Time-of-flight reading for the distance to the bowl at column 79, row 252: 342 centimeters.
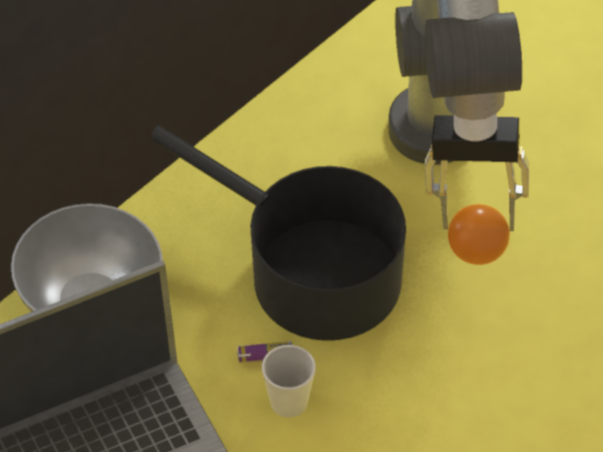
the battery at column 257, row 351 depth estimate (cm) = 334
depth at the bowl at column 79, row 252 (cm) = 342
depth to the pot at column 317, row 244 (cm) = 344
